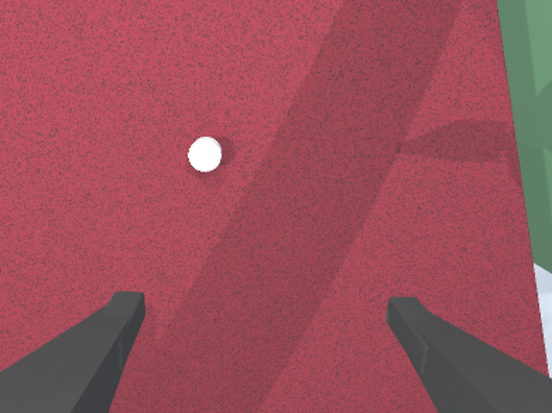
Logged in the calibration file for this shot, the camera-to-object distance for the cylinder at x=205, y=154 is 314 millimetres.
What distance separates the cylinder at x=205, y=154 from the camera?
314 millimetres.

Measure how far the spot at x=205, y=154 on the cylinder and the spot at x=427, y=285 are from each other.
Straight line: 239 millimetres.

